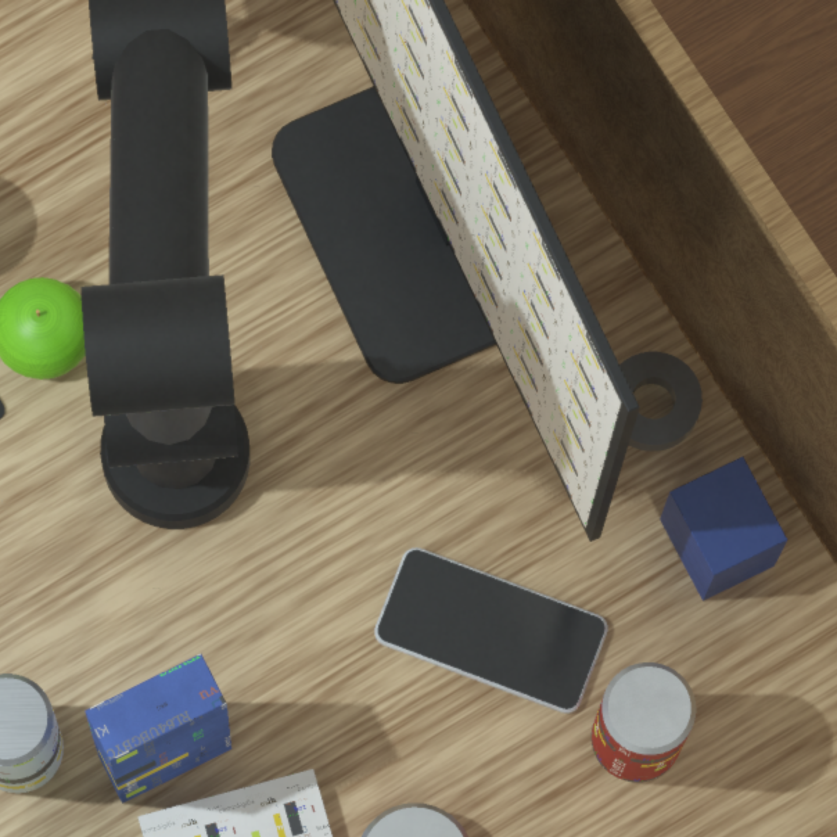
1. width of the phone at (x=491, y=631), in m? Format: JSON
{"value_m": 0.08}
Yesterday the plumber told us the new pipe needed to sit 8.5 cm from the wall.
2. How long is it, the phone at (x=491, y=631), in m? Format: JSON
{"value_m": 0.16}
